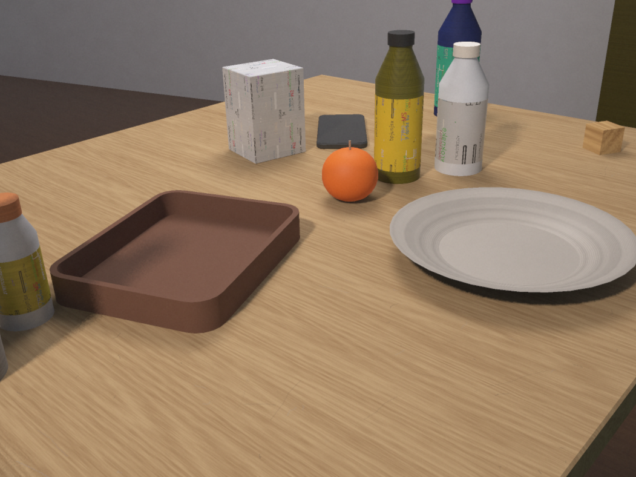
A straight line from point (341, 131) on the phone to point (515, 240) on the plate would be 38.3 cm long.
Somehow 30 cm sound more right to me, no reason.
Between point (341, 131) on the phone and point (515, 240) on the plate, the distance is 38.3 cm.
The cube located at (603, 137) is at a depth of 87.3 cm.
